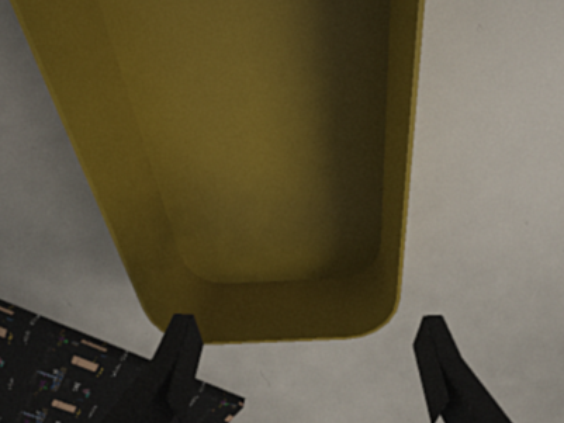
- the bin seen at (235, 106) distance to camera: 19cm
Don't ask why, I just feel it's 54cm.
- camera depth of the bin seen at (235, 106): 19cm
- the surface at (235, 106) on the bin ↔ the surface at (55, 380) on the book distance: 27cm
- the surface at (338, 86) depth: 18cm
